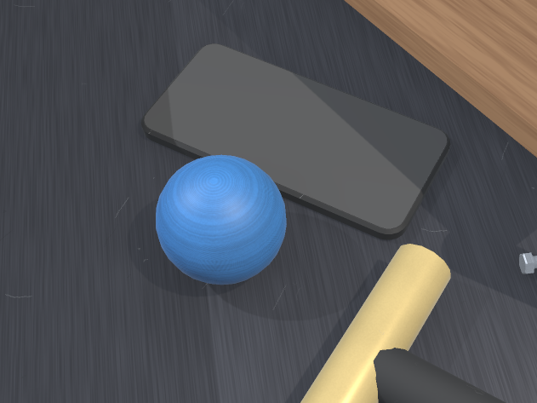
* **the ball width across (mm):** 54
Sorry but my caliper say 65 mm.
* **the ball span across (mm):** 65
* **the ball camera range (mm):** 371
